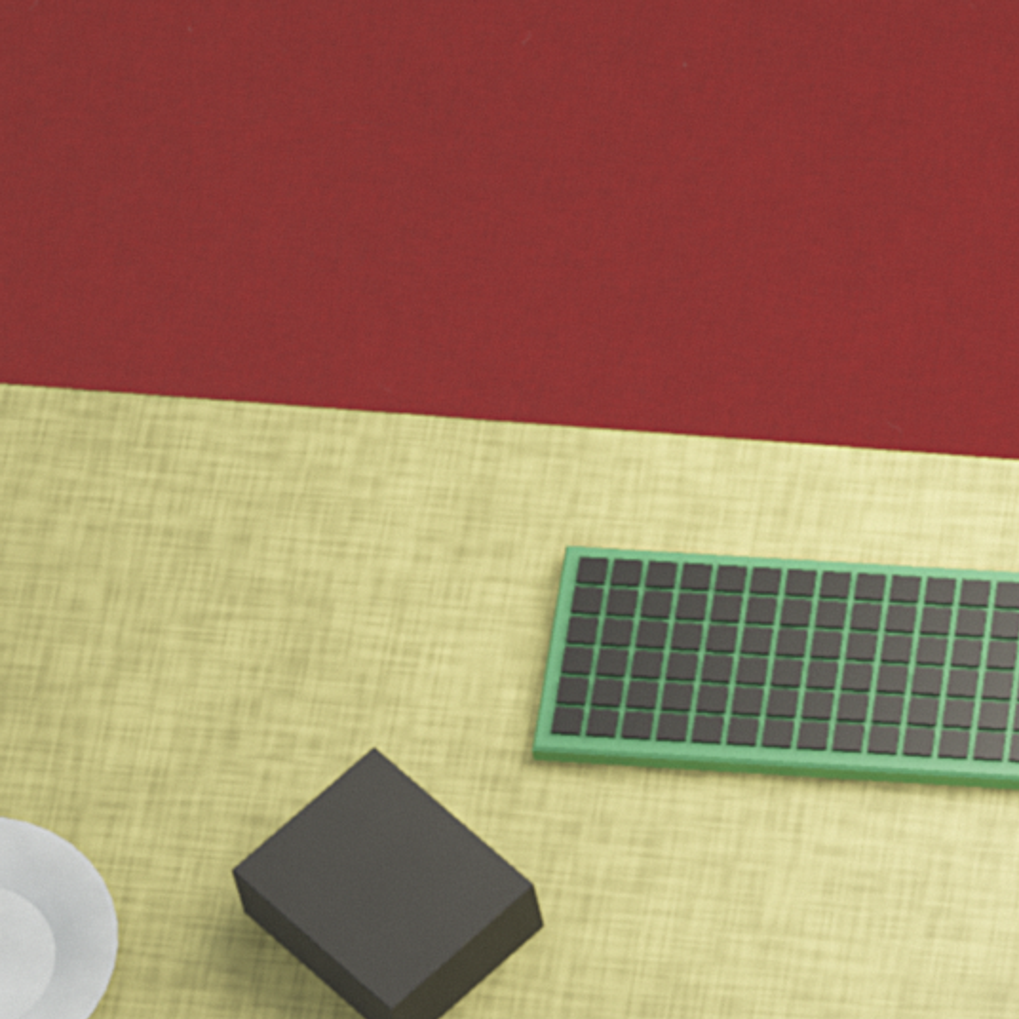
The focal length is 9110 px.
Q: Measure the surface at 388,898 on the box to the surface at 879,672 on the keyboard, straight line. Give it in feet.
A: approx. 1 ft
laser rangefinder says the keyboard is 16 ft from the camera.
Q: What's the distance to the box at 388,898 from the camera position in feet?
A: approx. 15.7 ft
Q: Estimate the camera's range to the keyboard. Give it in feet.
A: 16 ft
